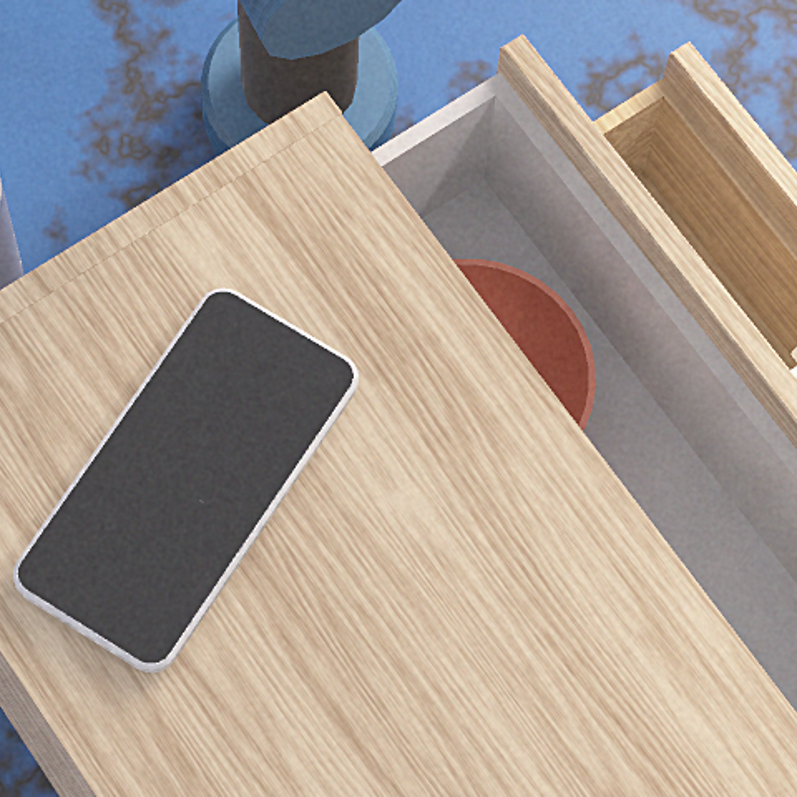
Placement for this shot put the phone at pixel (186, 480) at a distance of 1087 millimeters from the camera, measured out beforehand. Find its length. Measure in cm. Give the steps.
Distance = 108.7 cm (from the question)
Edge pixels: (81, 632), (289, 324)
Size in pixels = √((289 − 81)² + (632 − 324)²) = 372 px
Focal length ≈ 2750 px
True size = distance × size in pixels / focal length = 108.7 × 372 / 2750 = 14.7 cm
